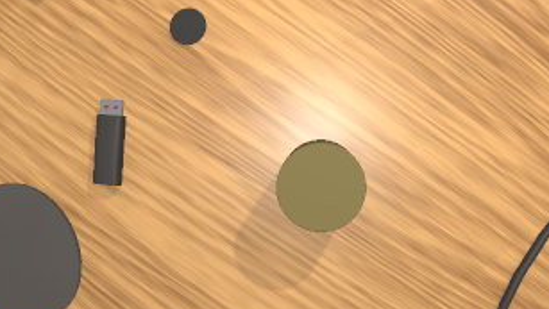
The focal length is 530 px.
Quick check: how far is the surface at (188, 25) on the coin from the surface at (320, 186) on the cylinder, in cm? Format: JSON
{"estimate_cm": 12}
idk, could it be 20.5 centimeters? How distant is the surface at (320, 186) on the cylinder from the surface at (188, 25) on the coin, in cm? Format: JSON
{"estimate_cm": 12}
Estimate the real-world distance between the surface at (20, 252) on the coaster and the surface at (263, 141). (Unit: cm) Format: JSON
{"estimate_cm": 17.3}
